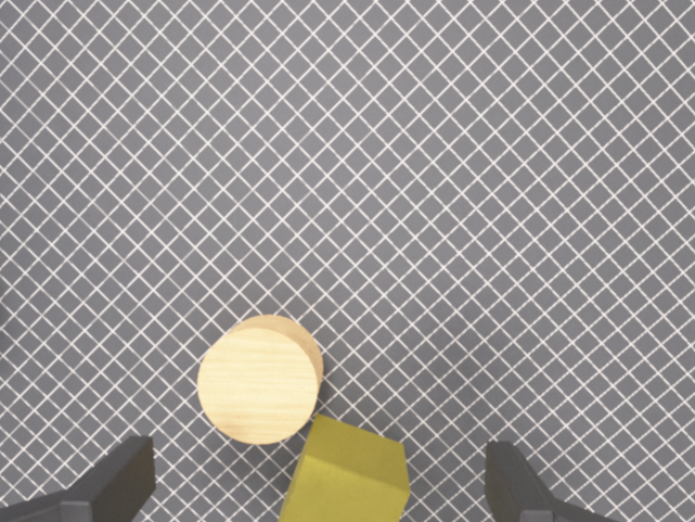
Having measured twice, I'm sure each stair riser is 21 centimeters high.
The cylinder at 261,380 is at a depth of 19.6 centimeters.
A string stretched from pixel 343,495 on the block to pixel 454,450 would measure 6.8 centimeters.
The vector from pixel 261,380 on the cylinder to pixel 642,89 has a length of 21.5 centimeters.
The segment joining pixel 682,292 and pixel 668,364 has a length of 3.5 centimeters.
